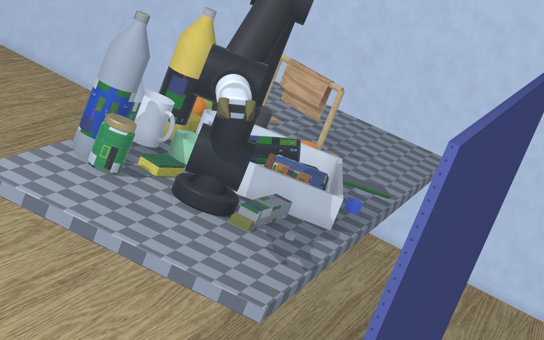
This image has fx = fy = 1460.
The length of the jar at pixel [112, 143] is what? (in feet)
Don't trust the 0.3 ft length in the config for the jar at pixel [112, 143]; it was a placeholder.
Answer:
approximately 0.4 ft
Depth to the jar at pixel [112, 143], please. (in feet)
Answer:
approximately 9.5 ft
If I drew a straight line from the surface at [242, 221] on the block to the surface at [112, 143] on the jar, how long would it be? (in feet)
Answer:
approximately 1 ft
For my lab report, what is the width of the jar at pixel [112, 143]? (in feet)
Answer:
approximately 0.2 ft
